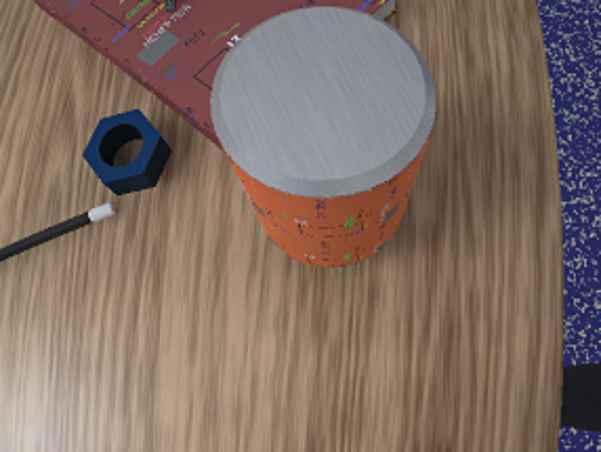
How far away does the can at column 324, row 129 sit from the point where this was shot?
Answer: Approx. 171 mm
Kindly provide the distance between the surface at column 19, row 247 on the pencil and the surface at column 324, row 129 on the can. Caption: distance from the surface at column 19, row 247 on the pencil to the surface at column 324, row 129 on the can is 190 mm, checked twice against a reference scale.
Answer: 190 mm
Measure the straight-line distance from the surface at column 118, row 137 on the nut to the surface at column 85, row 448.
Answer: Approx. 160 mm
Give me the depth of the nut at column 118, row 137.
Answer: Approx. 278 mm
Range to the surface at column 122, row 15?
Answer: Approx. 289 mm
